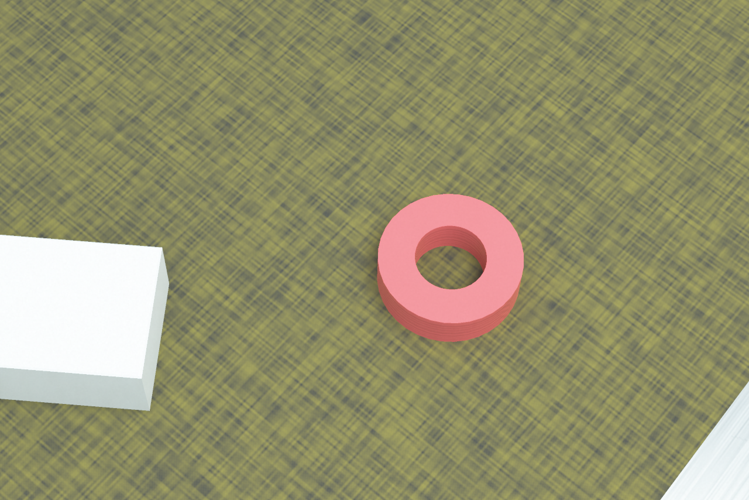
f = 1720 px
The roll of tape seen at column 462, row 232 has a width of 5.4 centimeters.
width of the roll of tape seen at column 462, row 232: 5.4 centimeters
